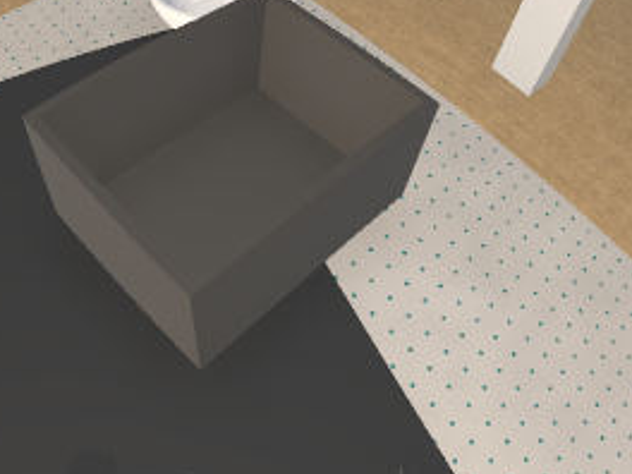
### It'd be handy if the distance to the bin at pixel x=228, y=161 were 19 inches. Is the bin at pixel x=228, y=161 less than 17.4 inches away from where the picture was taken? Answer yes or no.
yes

